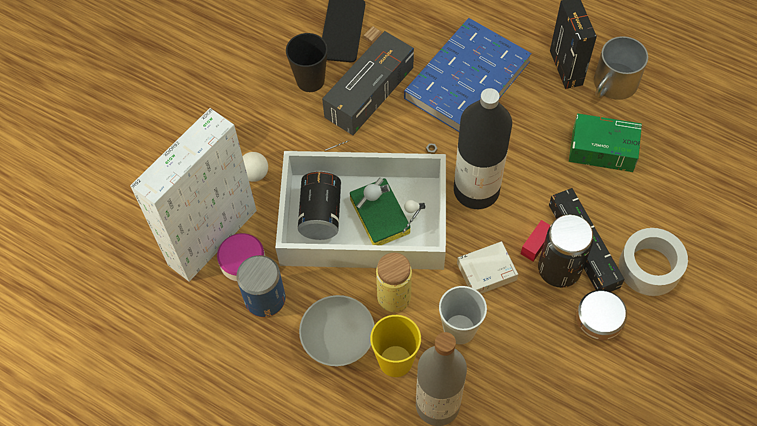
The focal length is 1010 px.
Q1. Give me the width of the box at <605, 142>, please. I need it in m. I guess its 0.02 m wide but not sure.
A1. 0.13

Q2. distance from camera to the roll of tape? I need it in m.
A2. 1.84

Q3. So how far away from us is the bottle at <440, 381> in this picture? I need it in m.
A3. 1.53

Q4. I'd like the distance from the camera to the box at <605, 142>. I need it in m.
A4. 1.91

